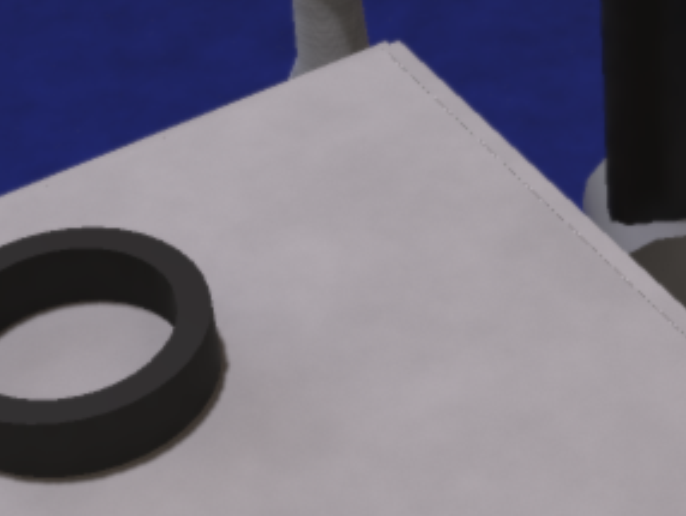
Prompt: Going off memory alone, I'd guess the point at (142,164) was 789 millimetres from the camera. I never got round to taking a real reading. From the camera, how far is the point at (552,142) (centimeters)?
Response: 264.8 centimetres

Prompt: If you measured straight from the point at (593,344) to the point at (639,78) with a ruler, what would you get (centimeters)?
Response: 21.2 centimetres

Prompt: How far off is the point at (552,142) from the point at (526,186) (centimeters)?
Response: 174.9 centimetres

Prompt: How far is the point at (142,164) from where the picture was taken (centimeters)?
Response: 94.2 centimetres

